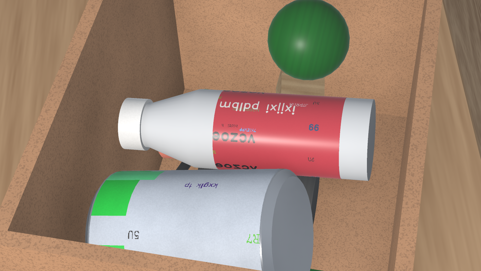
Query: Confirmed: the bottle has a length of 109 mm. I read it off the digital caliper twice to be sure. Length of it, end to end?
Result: 109 mm
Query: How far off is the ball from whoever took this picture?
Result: 486 mm
